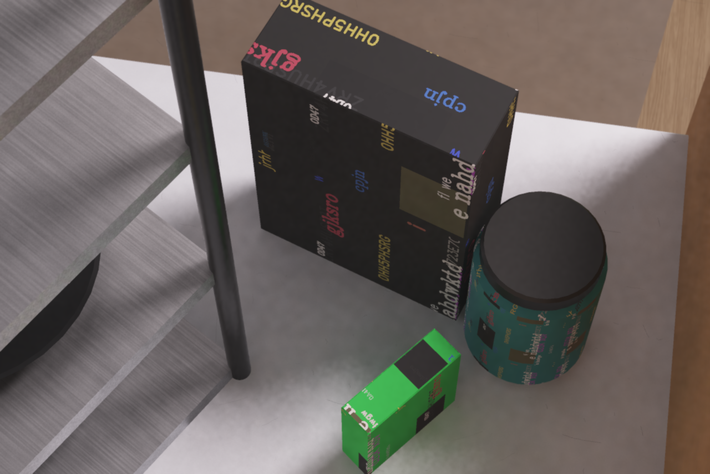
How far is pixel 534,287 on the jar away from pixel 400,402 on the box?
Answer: ~11cm
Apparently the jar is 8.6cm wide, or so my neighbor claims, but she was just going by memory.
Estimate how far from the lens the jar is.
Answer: ~97.1cm
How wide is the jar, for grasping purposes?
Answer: ~8.1cm
